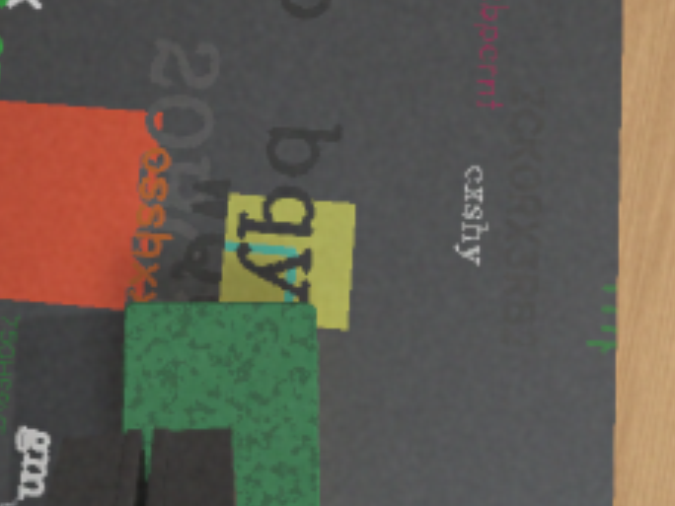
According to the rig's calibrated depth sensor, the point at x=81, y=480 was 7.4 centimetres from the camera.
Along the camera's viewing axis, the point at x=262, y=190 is 30.8 centimetres out.
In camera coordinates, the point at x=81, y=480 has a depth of 7.4 centimetres.
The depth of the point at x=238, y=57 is 31.3 centimetres.
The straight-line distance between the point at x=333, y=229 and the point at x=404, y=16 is 6.8 centimetres.
